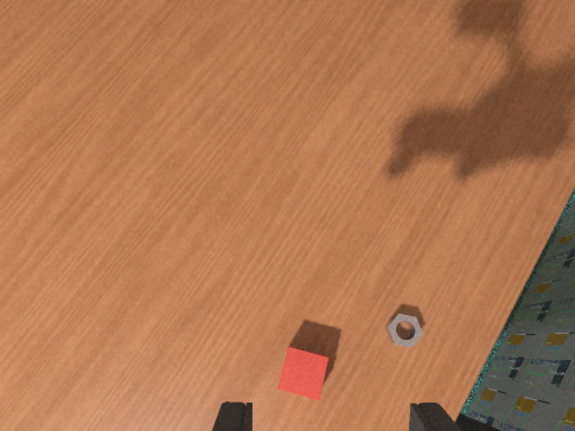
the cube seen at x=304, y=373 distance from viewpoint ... 14.9 inches.
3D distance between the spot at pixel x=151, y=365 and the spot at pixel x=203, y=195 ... 8 inches.
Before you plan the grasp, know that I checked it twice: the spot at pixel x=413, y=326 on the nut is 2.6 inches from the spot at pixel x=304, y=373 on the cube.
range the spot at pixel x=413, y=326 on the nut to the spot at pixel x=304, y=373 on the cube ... 2.6 inches.
